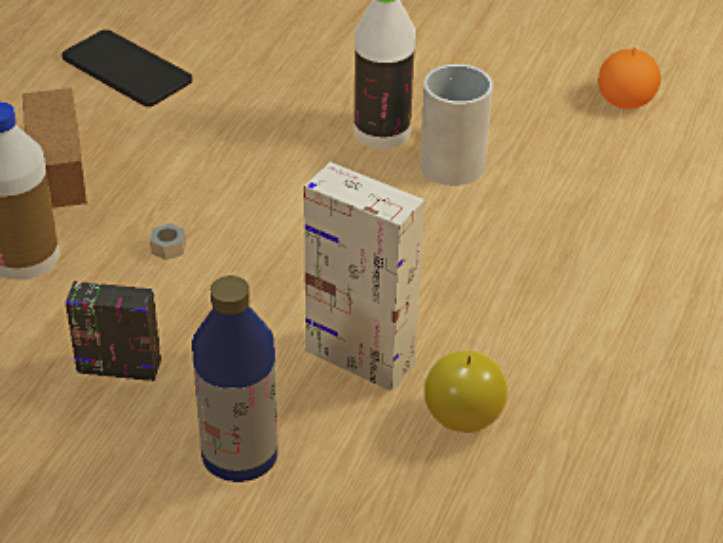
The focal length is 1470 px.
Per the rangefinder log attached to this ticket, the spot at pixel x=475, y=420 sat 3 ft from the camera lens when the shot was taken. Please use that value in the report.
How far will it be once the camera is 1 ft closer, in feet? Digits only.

2

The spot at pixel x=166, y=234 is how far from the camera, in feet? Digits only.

4

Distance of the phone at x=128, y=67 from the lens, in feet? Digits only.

4

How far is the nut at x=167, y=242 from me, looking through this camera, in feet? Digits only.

3

